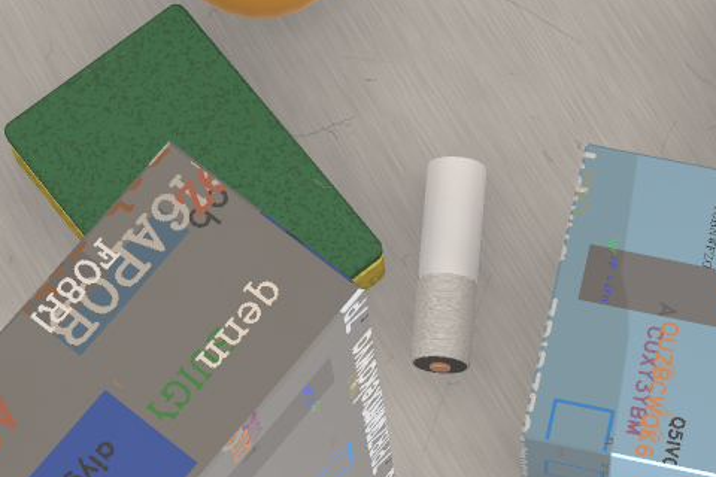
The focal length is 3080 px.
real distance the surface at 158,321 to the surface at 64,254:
0.345 m
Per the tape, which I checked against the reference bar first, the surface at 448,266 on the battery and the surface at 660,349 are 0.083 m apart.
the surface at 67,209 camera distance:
0.871 m
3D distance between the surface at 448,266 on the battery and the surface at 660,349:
0.083 m
